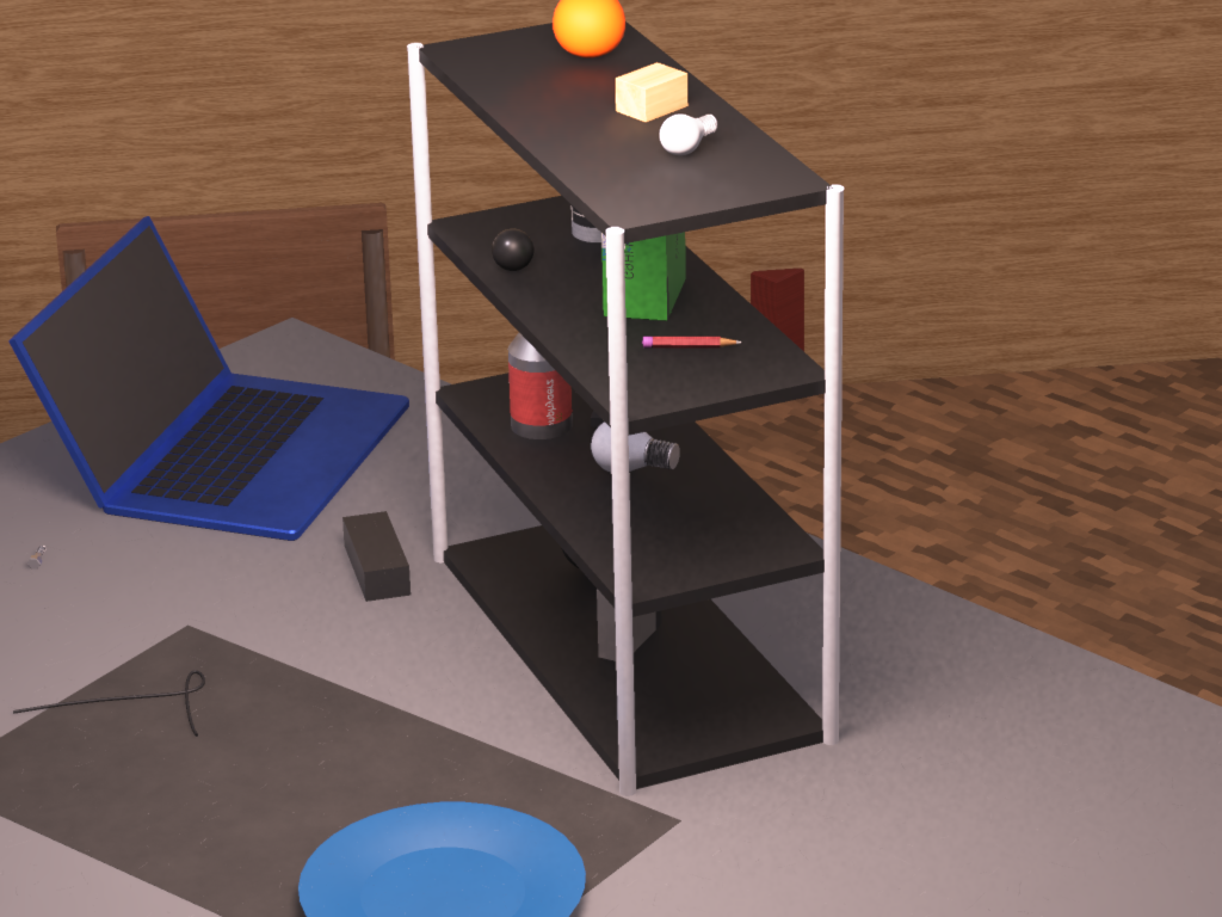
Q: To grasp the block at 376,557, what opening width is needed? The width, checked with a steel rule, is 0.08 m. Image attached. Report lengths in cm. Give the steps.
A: Real size = 8.0 cm (given)
No estimate is needed, so the answer is 8.0 cm.
